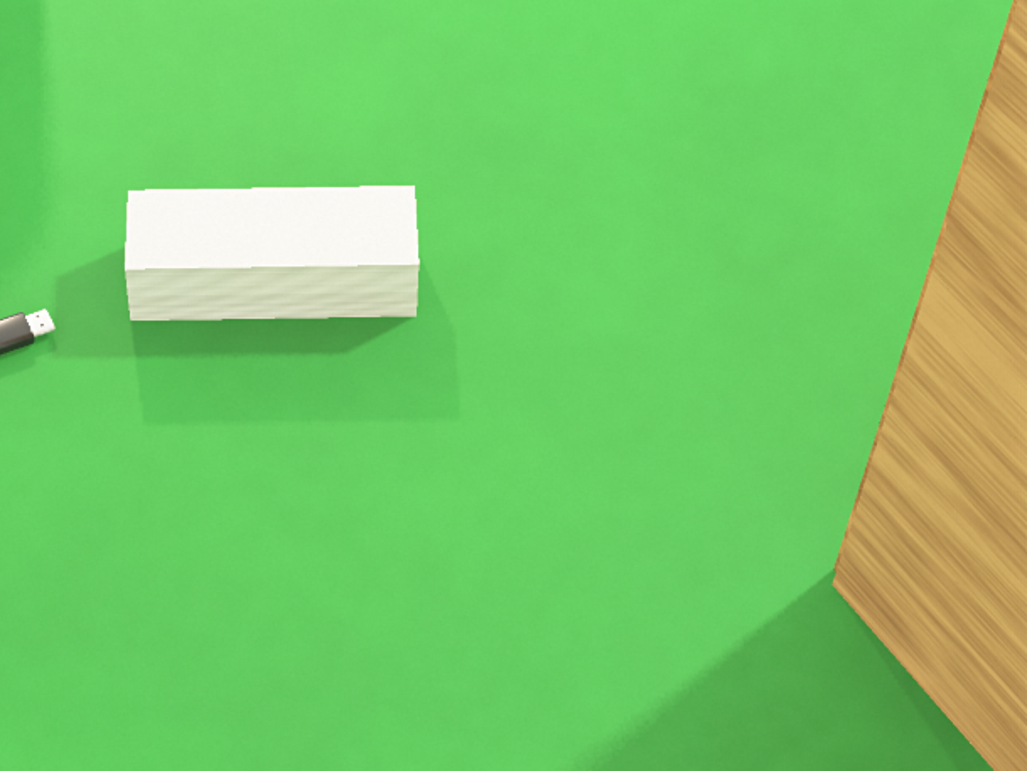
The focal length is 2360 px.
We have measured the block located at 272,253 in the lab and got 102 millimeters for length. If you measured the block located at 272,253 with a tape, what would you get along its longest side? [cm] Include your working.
Actual size ≈ 10.2 cm, as given
No estimate is needed, so the answer is 10.2 cm.
